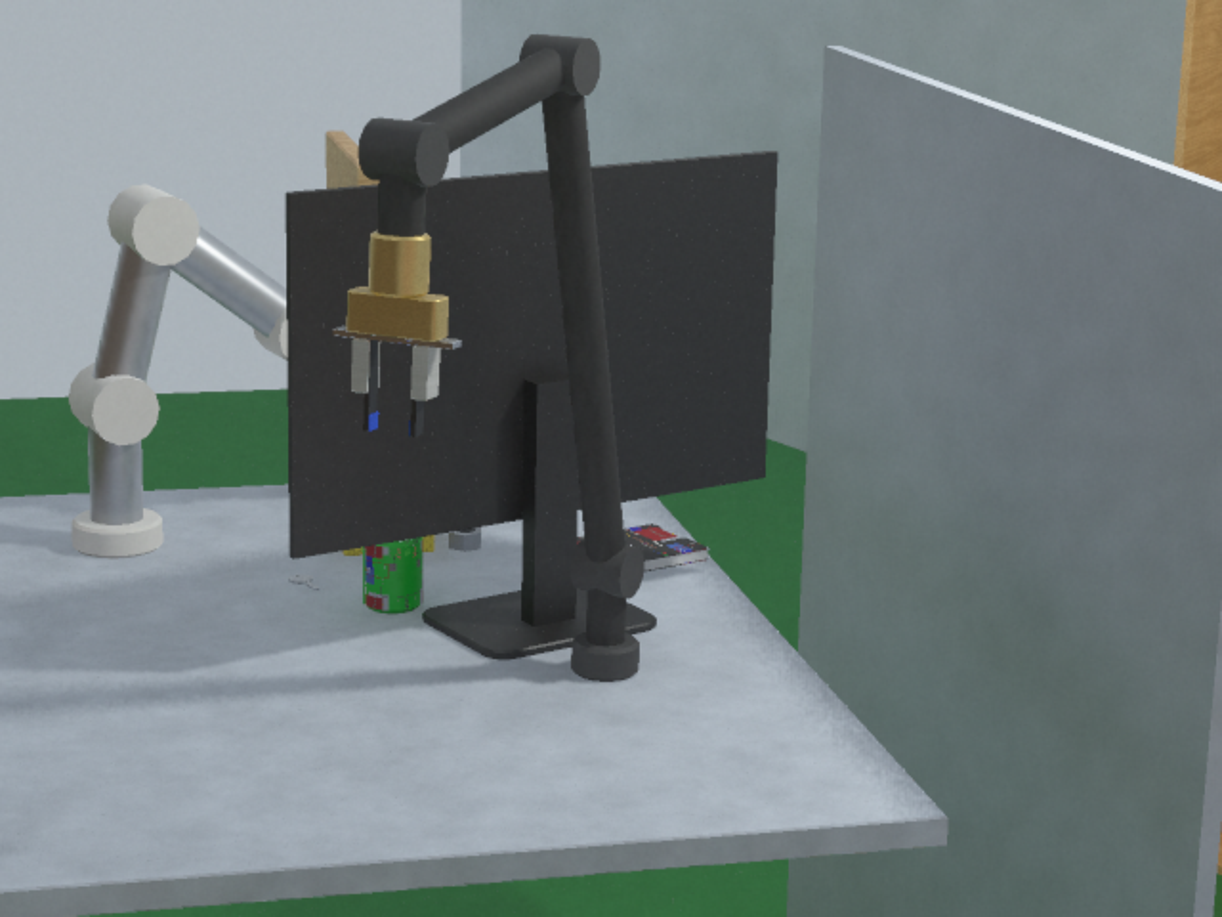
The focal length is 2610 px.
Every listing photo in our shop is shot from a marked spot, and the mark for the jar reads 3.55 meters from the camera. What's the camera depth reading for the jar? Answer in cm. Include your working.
Depth ≈ 355.0 cm, as given
There's nothing to calculate: the depth is 355.0 cm.
